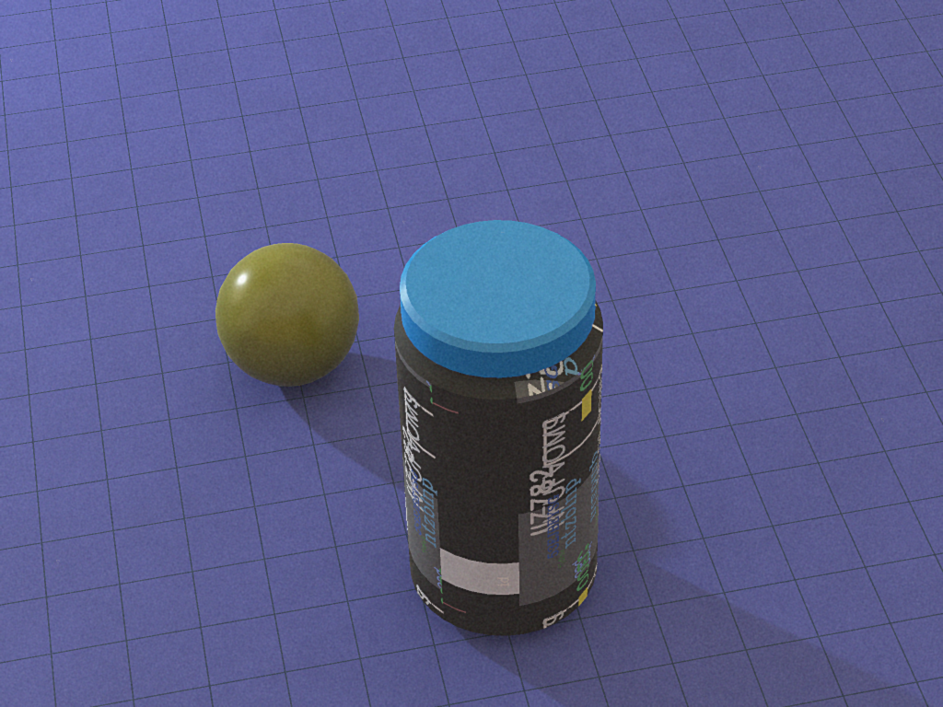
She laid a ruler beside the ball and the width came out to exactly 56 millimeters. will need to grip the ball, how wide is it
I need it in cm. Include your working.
True size = 5.6 cm (from the question)
Answer: 5.6 cm
